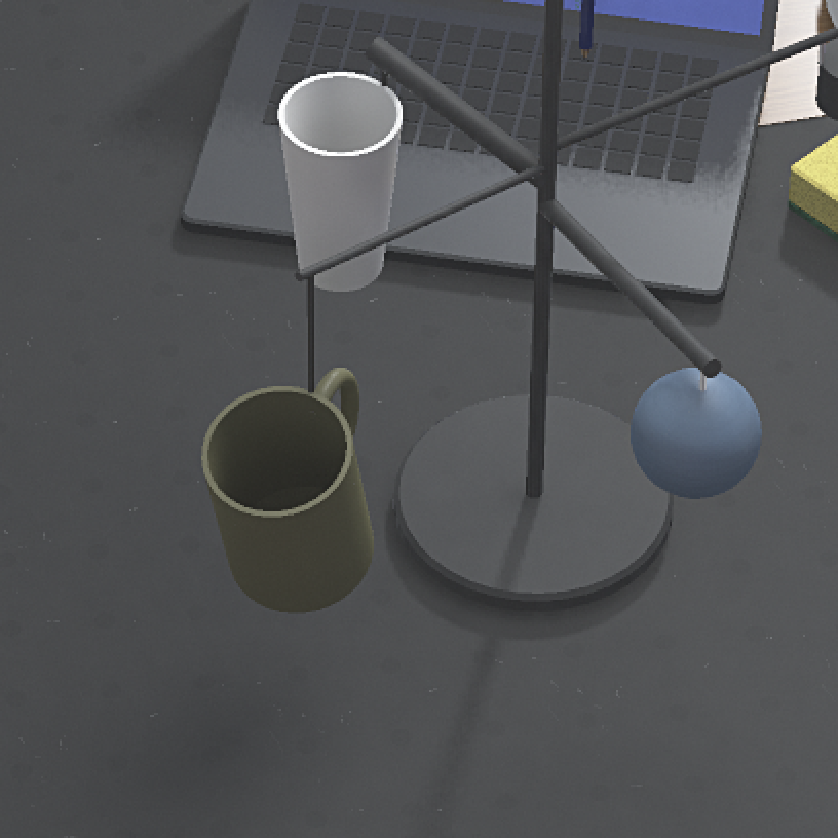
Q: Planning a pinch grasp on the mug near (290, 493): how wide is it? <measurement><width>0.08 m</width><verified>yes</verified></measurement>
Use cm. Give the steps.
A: Physical span = 8.0 cm, as given
Answer: 8.0 cm
